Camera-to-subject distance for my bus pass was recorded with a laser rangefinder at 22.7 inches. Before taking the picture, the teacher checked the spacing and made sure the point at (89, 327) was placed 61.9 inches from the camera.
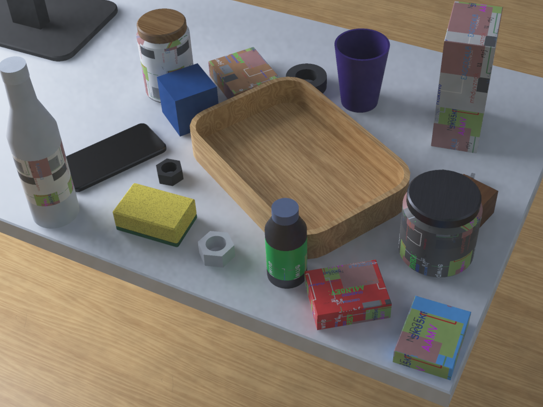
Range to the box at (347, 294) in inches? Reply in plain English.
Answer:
The camera is 32.8 inches from the box at (347, 294).
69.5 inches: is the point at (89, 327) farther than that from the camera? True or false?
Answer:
false
